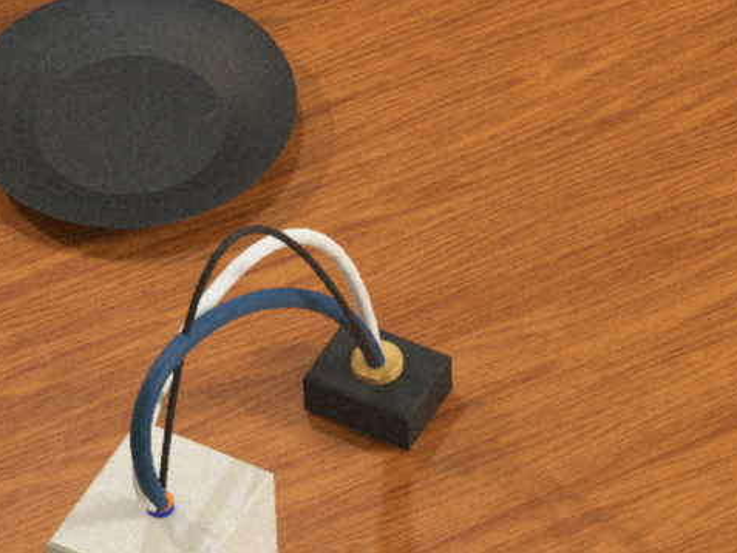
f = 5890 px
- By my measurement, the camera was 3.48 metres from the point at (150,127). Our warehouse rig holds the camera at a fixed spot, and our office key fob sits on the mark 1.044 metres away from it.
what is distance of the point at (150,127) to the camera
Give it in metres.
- 3.48 m
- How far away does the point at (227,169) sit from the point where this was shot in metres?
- about 3.45 m
